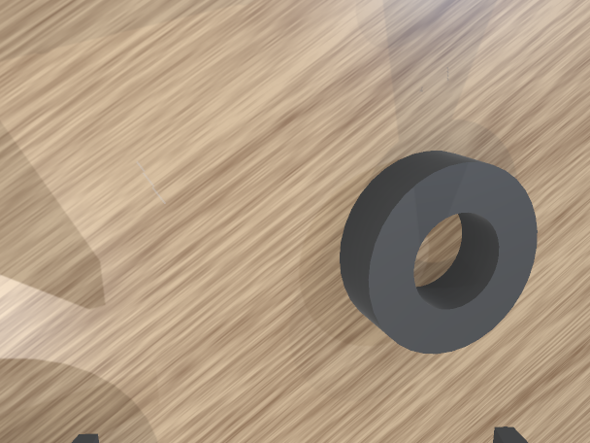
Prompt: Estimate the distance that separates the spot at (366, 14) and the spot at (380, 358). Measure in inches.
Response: 4.5 inches

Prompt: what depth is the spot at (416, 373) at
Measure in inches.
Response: 8.8 inches

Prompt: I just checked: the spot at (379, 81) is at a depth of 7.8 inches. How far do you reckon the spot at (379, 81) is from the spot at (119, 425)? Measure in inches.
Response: 5.5 inches

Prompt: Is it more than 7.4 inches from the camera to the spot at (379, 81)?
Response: yes

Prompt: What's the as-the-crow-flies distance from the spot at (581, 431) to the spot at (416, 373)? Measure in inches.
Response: 4.4 inches

